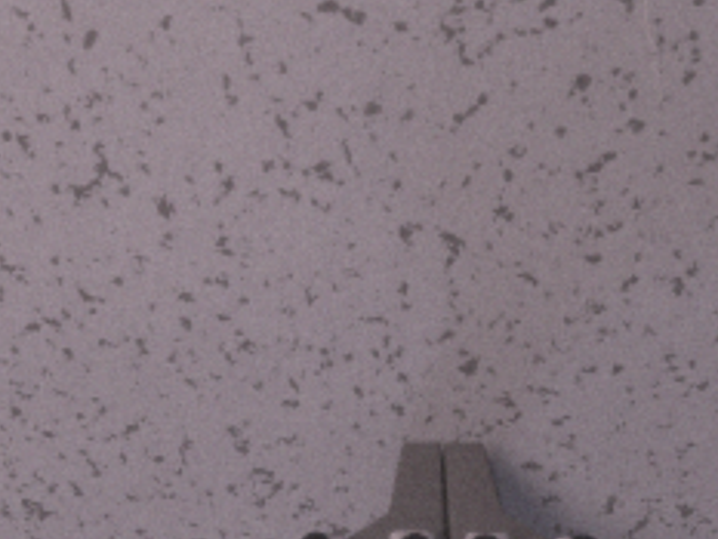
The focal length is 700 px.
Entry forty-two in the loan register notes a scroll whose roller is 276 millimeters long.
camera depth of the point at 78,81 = 113 millimeters
